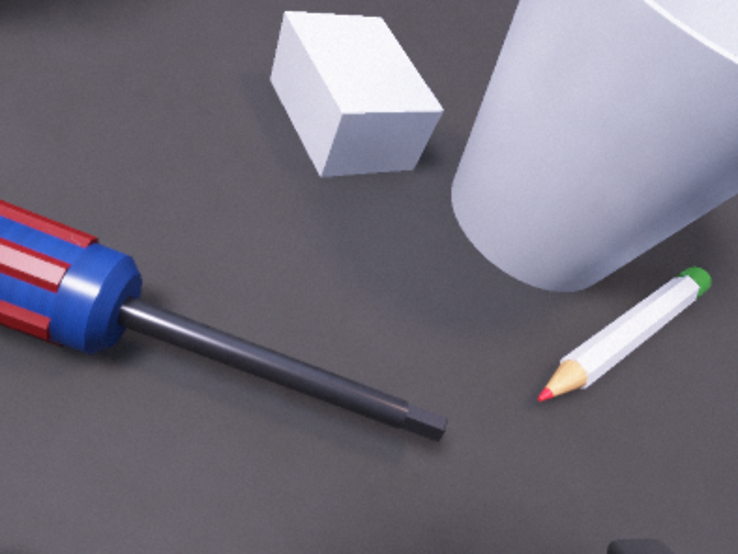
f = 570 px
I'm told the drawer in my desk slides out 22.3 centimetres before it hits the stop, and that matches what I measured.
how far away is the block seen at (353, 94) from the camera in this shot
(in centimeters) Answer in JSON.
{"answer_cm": 17.7}
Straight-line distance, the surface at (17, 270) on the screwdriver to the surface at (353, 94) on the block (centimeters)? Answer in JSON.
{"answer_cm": 10.6}
